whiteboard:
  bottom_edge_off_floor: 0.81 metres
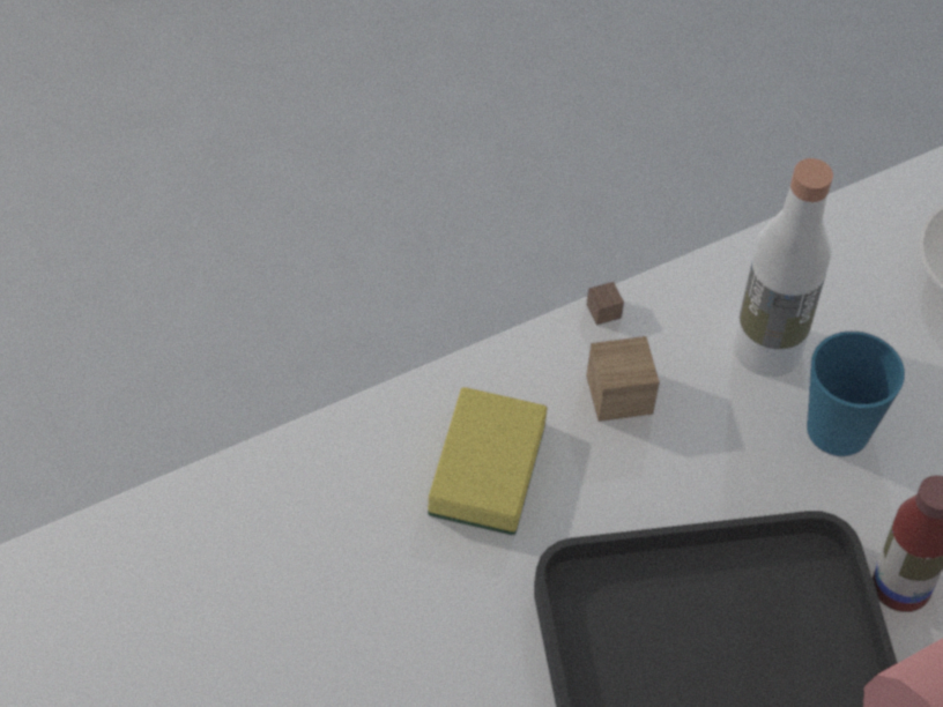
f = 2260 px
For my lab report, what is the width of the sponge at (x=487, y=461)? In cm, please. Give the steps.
Distance ≈ 181.7 cm
Edges: (443, 448), (531, 472)
Apparent size = √((531 - 443)² + (472 - 448)²) = 91 px
Real size = distance × apparent size / focal length = 181.7 × 91 / 2260 = 7.3 cm
